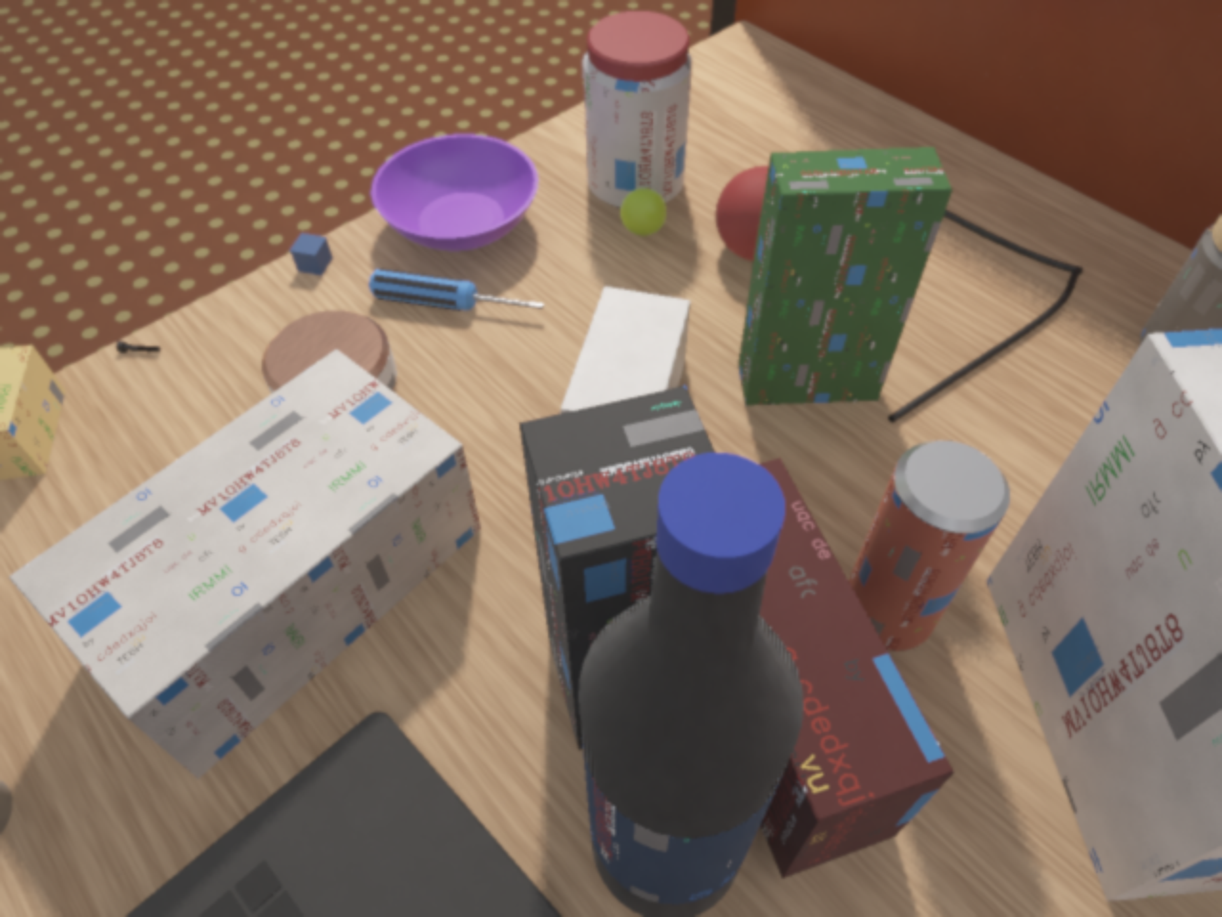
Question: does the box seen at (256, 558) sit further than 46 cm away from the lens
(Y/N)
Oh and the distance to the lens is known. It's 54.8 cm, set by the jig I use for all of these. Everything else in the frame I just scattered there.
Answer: Y.

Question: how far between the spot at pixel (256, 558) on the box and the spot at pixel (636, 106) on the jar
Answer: About 51 cm.

